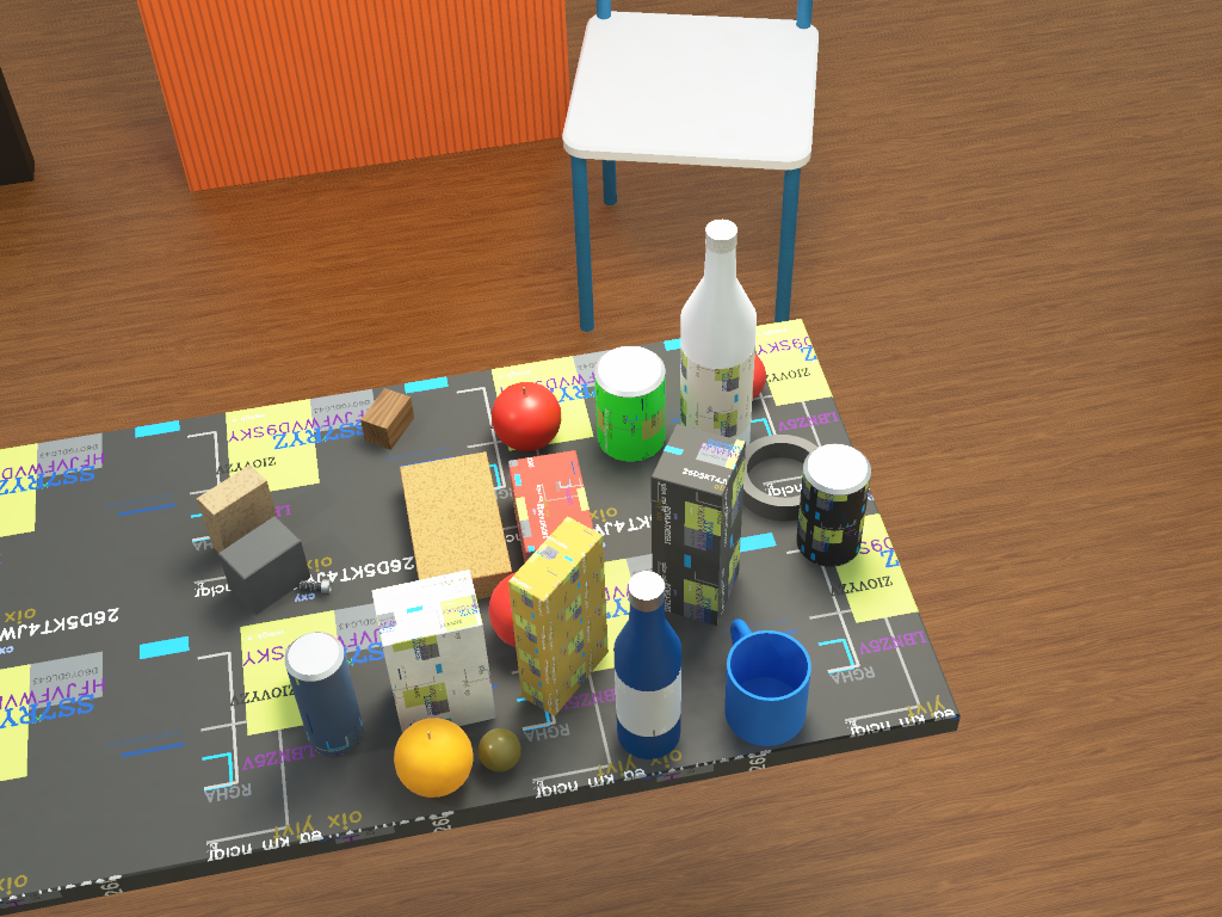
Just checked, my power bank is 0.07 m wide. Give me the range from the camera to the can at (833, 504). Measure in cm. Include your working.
Physical size ≈ 6.4 cm
Edge pixels: (800, 501), (865, 509)
Apparent size = √((865 - 800)² + (509 - 501)²) = 65 px
Focal length ≈ 1660 px
Depth = focal length × physical size / apparent size = 1660 × 6.4 / 65 = 163.4 cm
